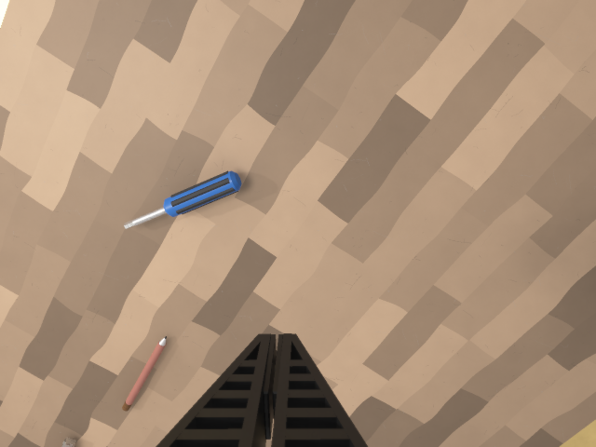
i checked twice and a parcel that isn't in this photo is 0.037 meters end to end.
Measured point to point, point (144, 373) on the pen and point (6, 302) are 0.162 meters apart.
